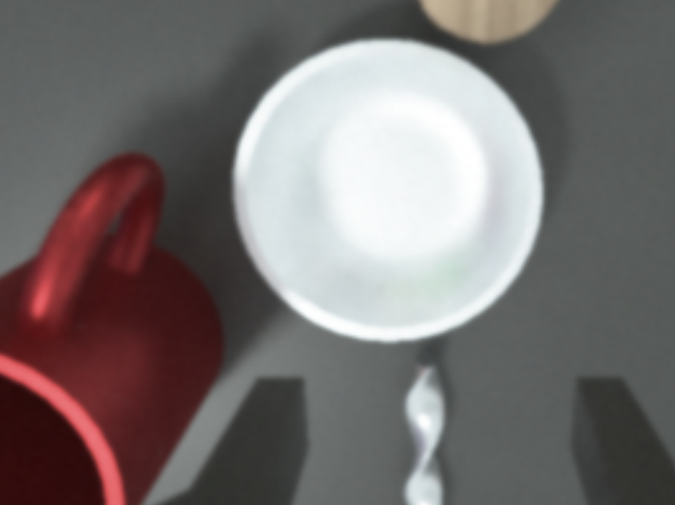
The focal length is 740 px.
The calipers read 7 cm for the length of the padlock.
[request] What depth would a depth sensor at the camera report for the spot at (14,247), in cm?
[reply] about 23.2 cm
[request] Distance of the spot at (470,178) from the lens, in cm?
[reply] about 20.4 cm
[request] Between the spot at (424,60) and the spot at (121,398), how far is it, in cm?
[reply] about 10.6 cm
